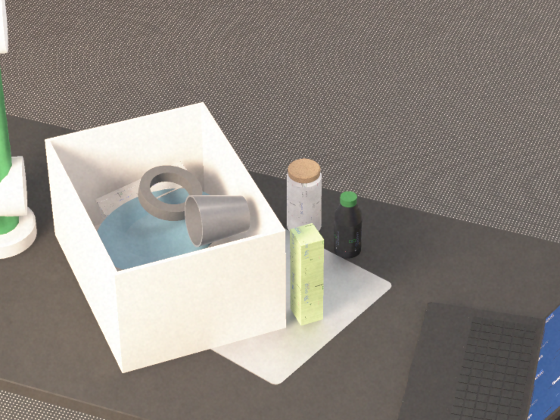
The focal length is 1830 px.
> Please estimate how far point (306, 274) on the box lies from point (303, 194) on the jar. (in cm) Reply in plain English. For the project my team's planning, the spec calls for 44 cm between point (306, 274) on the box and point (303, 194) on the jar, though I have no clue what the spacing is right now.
About 23 cm, straight-line.
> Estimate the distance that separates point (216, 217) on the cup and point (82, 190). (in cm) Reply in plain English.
About 36 cm, straight-line.
